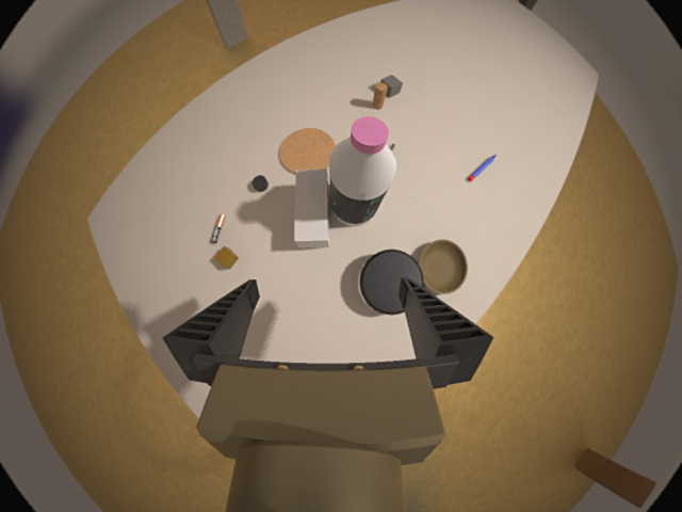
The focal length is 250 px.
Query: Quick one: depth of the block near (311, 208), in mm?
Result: 304
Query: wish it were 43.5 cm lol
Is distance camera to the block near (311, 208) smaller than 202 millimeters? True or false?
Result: False.
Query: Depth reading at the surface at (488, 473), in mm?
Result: 1055
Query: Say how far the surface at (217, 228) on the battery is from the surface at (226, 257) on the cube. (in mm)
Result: 52
